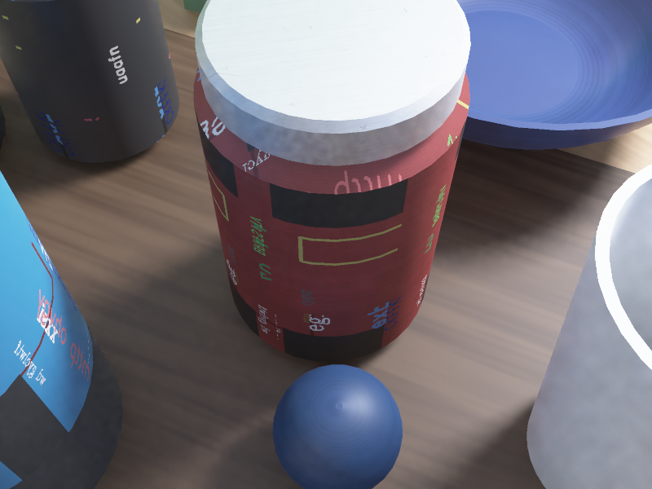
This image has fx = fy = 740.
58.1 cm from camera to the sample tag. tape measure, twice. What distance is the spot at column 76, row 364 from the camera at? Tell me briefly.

20.1 cm, roughly.

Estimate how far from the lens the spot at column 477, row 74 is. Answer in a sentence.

The spot at column 477, row 74 sits about 33.5 cm away.

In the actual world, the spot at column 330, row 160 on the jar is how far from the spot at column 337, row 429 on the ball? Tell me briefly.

approx 8.1 cm

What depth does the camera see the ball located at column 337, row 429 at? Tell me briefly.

Looks like 20.7 cm.

